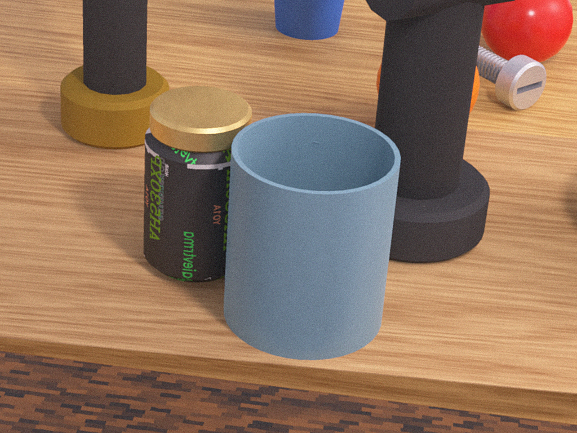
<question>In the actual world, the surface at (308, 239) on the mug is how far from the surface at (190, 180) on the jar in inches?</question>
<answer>It comes to 3.6 inches.</answer>
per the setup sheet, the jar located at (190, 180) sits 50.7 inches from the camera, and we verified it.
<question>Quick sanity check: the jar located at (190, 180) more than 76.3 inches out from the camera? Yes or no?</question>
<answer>no</answer>
